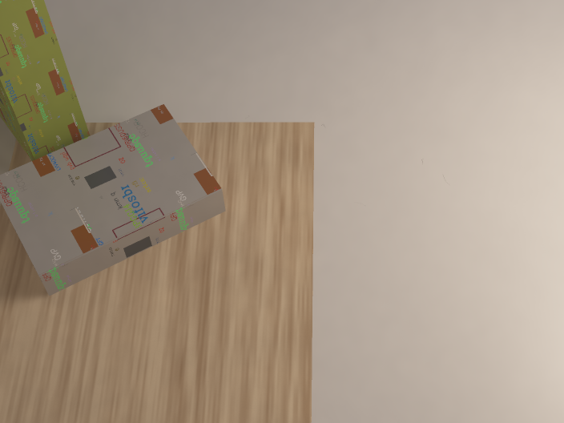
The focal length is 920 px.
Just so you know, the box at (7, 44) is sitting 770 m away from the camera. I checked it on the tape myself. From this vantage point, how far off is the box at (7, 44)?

Roughly 773 mm. The 770 m figure must have the wrong number or unit.

